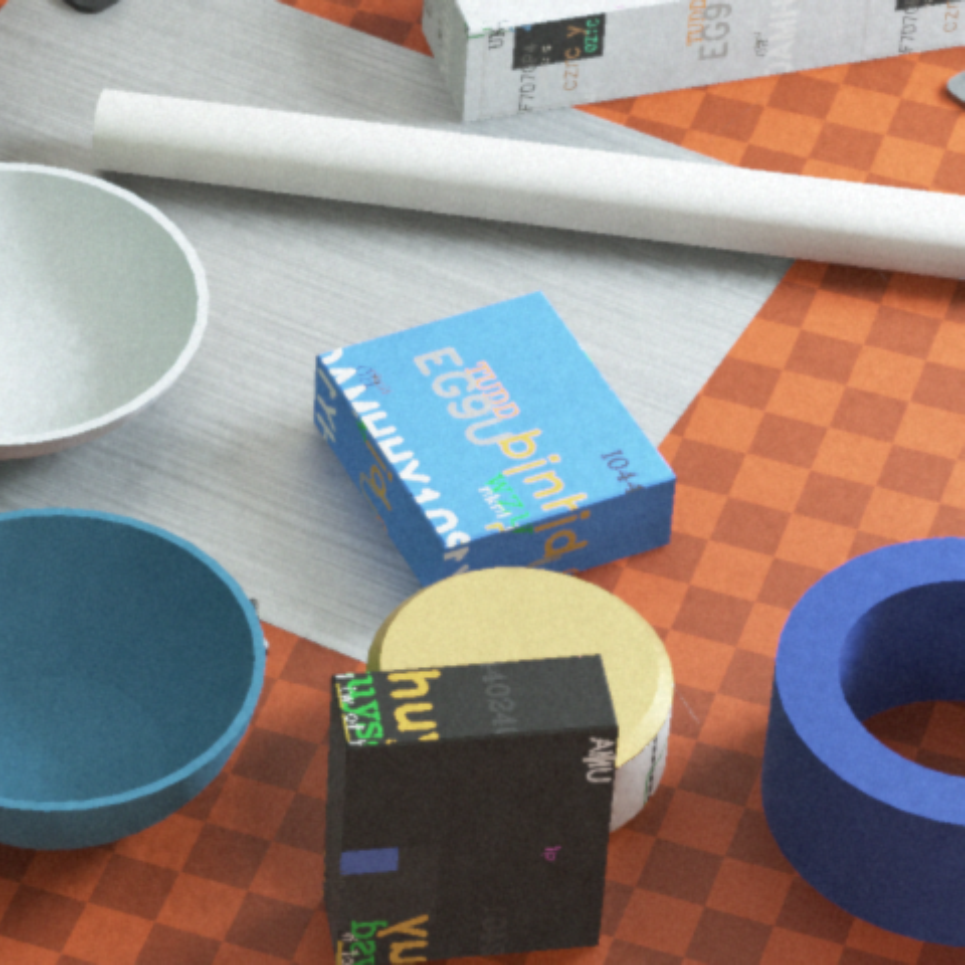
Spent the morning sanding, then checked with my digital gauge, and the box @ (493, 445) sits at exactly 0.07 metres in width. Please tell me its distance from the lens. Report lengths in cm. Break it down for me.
True size ≈ 7.0 cm (as stated)
Opposite edges: (359, 489), (627, 411)
Size in pixels = √((627 - 359)² + (489 - 411)²) = 279 px
Focal length ≈ 5270 px
Distance from the camera = focal length · true size / size in pixels = 5270 · 7.0 / 279 = 132.2 cm
